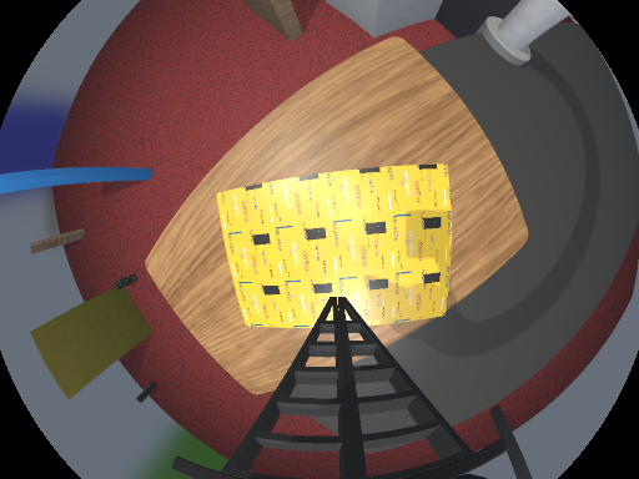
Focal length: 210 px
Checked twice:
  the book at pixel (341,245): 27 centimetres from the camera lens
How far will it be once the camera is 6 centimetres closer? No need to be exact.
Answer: 21 centimetres.
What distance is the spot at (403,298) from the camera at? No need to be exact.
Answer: Around 27 centimetres.
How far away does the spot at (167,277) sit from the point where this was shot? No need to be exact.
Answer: Around 39 centimetres.
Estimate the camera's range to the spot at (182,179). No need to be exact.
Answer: Around 154 centimetres.
